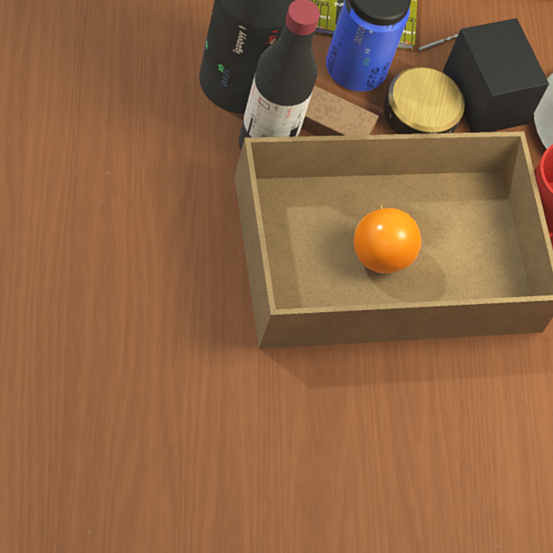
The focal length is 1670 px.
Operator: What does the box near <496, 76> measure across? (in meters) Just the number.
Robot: 0.09
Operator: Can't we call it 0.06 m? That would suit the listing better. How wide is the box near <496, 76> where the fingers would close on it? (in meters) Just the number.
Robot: 0.09
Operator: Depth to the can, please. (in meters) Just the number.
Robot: 1.8
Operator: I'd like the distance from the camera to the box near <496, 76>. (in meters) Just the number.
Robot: 1.78
